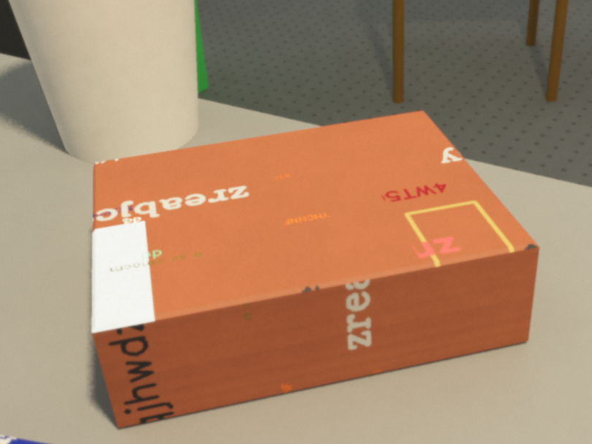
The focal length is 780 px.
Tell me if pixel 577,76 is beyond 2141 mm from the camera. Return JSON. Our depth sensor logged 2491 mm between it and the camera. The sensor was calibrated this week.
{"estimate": true}
